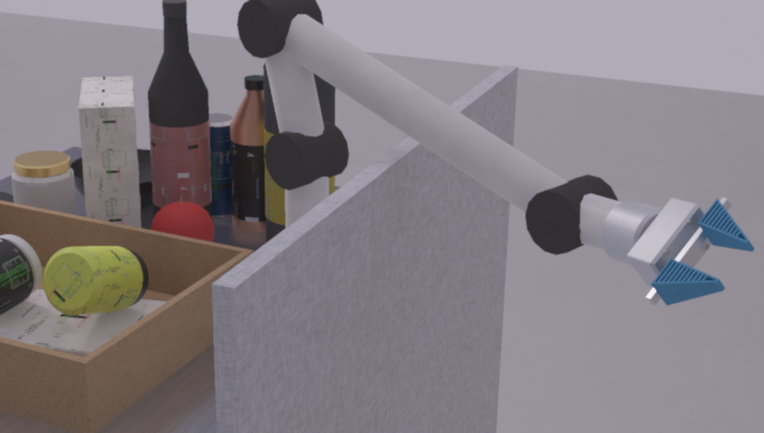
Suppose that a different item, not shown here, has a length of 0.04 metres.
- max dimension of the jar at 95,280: 0.12 metres
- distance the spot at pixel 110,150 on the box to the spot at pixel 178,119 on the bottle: 0.12 metres
